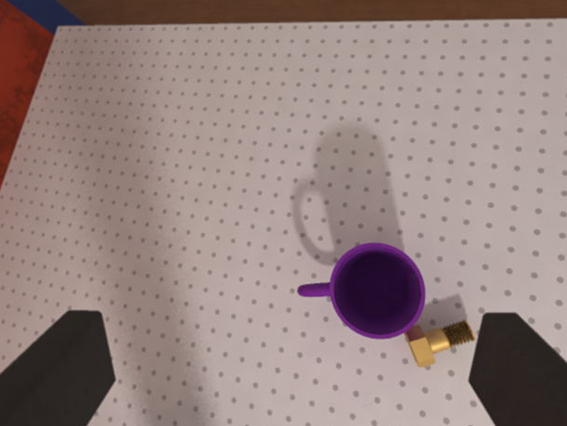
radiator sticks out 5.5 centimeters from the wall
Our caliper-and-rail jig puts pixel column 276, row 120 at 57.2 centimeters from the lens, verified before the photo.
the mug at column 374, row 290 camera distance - 47 centimeters
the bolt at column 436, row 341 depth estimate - 41.1 centimeters
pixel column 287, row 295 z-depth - 51.2 centimeters
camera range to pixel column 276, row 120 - 57.2 centimeters
